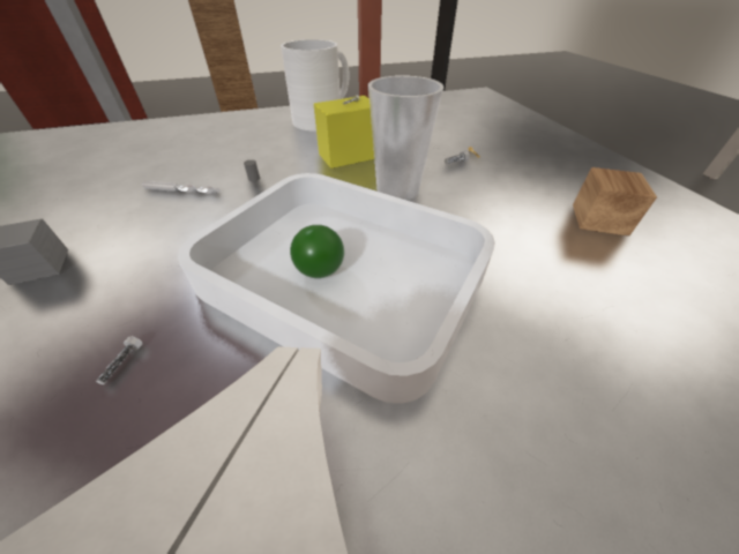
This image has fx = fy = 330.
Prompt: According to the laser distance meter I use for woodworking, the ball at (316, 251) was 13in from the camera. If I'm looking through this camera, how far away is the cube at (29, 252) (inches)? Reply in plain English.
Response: 13.9in from the camera.

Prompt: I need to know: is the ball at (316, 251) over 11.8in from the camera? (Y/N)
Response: Y.

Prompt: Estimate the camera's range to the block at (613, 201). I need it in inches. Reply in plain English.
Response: The camera is 16.1in from the block at (613, 201).

